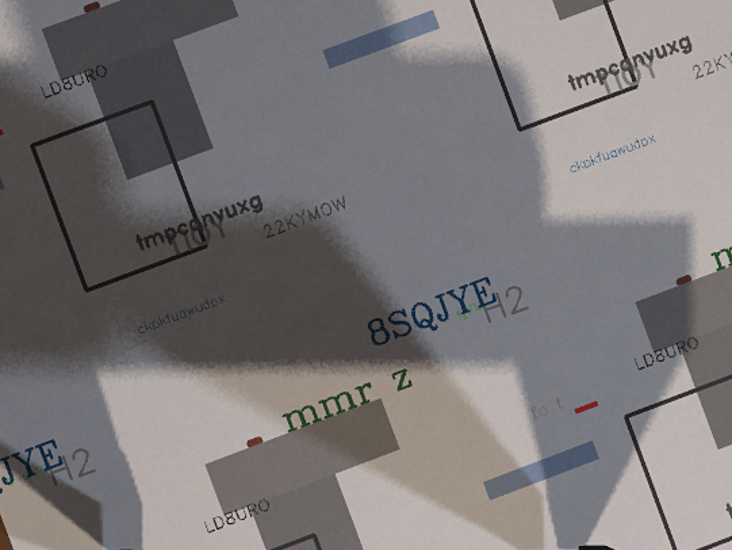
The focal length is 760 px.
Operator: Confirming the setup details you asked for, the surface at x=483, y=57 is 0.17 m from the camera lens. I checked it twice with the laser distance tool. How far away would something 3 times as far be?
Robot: 0.51 m
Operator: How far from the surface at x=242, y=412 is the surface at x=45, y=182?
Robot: Roughly 0.068 m
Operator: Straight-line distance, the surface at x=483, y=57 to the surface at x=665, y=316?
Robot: Roughly 0.071 m
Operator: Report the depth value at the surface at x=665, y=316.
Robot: Roughly 0.172 m
